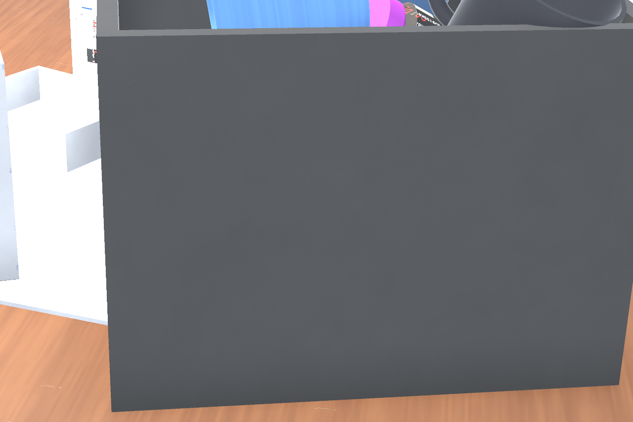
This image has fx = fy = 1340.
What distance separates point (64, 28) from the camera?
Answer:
Depth: 147.1 cm.
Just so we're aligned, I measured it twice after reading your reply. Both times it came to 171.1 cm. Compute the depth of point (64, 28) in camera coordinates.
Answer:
No need to estimate: it's 171.1 cm.
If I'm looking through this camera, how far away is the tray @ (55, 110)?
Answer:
The camera is 140.7 cm from the tray @ (55, 110).
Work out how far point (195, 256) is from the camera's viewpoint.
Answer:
84.5 cm from the camera.
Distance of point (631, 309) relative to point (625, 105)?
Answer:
It comes to 24.9 cm.
